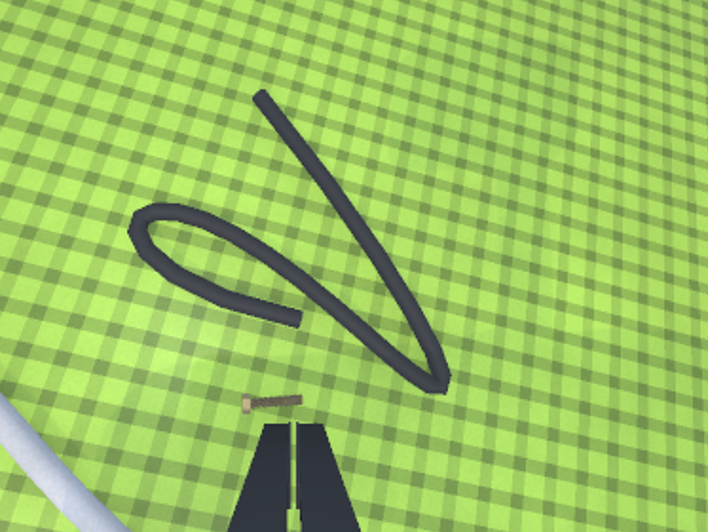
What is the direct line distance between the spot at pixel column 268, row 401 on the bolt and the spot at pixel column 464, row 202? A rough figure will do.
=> The vector from the spot at pixel column 268, row 401 on the bolt to the spot at pixel column 464, row 202 has a length of 9 cm.
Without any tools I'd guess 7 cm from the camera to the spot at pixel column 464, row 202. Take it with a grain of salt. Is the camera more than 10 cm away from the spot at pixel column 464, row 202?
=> Yes.
